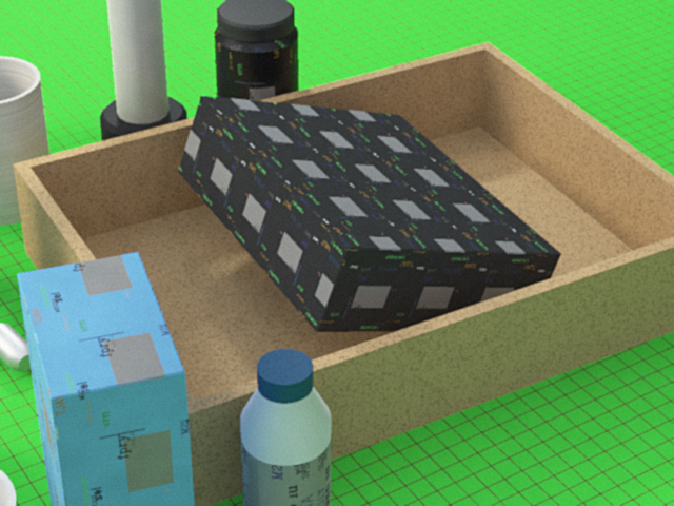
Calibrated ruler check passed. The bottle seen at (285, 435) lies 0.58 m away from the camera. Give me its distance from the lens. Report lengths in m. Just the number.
0.58

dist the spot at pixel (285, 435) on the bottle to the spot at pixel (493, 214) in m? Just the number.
0.211

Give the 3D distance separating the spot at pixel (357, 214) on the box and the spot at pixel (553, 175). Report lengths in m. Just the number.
0.204

